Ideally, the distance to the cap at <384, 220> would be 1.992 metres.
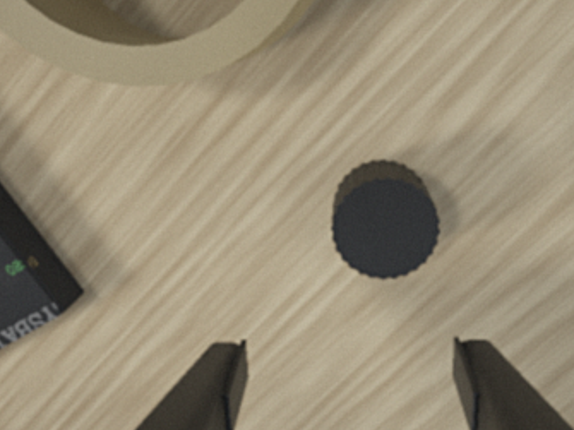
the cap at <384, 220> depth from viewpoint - 0.174 metres
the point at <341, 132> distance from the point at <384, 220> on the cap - 0.035 metres
